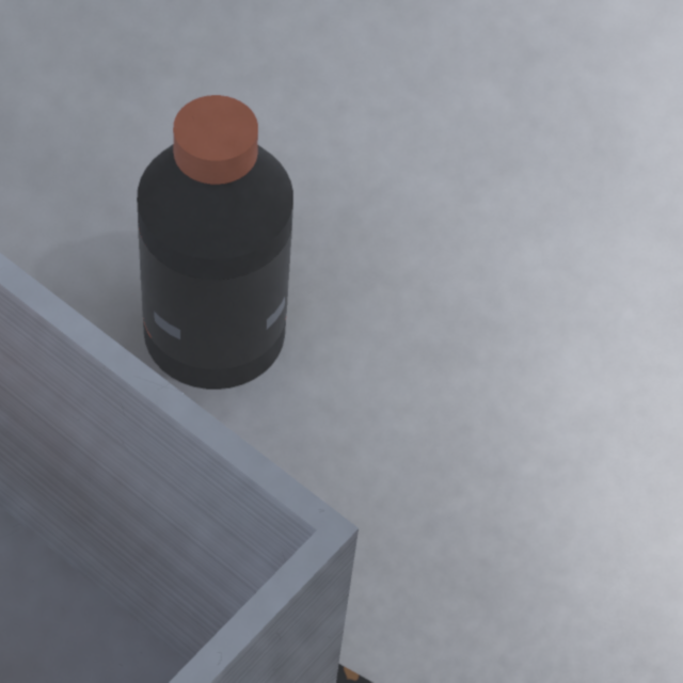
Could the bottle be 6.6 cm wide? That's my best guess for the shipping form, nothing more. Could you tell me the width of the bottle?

5.6 cm

